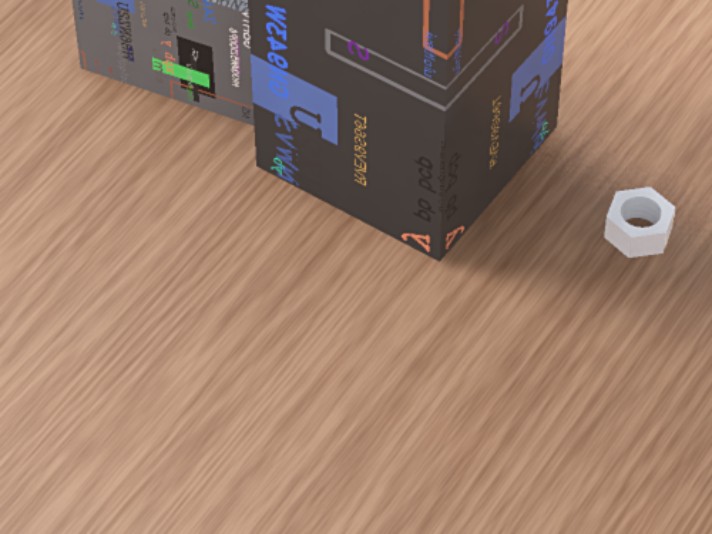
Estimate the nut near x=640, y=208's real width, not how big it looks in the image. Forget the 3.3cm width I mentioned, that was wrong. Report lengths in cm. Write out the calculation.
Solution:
Distance ~ 74.0 cm
Opposite edges: (608, 211), (670, 233)
Apparent span = sqrt((670 - 608)**2 + (233 - 211)**2) = 66 px
Focal length ~ 2380 px
Real span = distance * apparent span / focal length = 74.0 * 66 / 2380 = 2.1 cm
